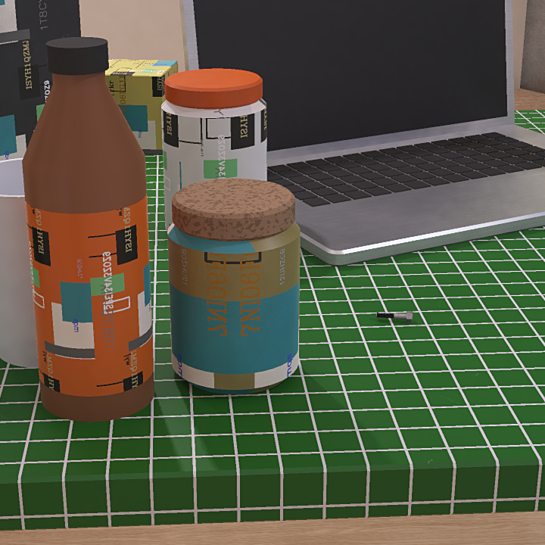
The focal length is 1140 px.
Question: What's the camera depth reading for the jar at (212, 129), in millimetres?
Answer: 802 mm

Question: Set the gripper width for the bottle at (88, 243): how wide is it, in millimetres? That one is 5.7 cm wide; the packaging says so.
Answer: 57 mm

